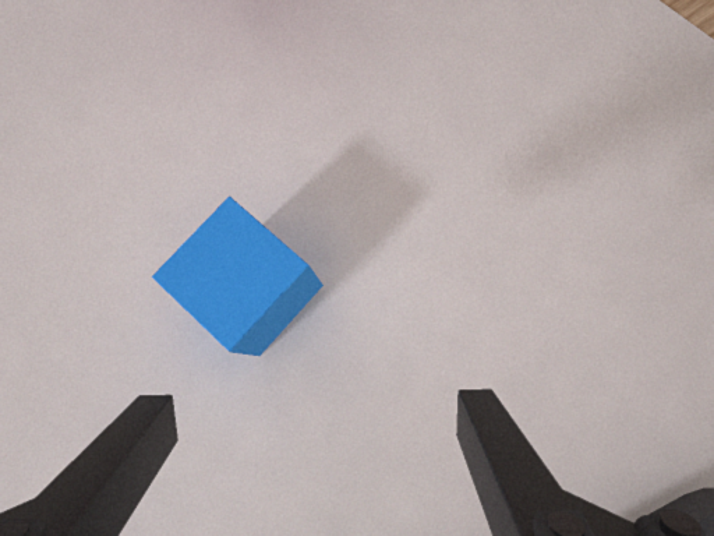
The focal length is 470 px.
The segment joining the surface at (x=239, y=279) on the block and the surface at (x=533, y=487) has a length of 4.6 inches.
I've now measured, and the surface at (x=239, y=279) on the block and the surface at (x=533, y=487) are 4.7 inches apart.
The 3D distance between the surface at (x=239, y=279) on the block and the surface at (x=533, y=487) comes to 4.7 inches.
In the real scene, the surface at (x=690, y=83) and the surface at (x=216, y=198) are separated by 8.9 inches, point to point.
